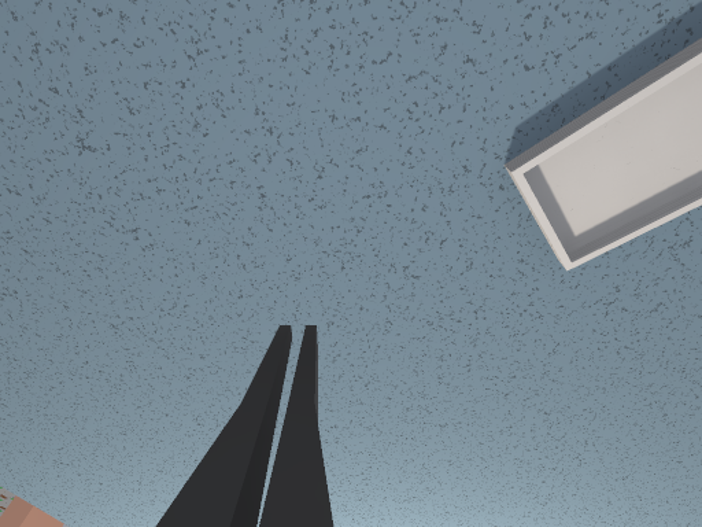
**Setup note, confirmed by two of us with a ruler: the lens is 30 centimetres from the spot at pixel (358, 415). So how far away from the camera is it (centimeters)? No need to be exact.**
30 centimetres.

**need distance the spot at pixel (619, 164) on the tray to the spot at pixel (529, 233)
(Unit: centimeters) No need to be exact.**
5 centimetres.

